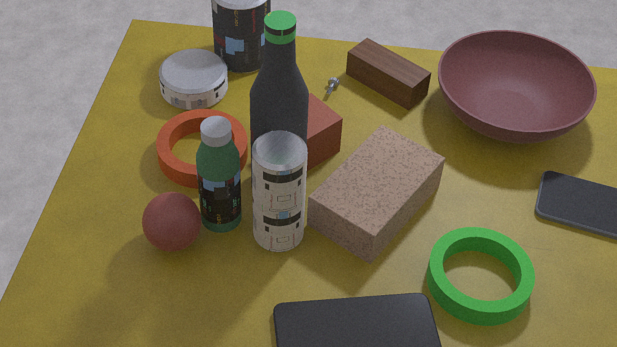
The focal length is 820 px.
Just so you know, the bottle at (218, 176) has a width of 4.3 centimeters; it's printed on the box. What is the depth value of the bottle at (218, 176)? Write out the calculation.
Physical span ~ 4.3 cm (your figure)
Opposite edges: (197, 175), (239, 173)
Apparent span = sqrt((239 - 197)**2 + (175 - 173)**2) = 42 px
Distance from the camera = focal length * physical span / apparent span = 820 * 4.3 / 42 = 84.0 cm
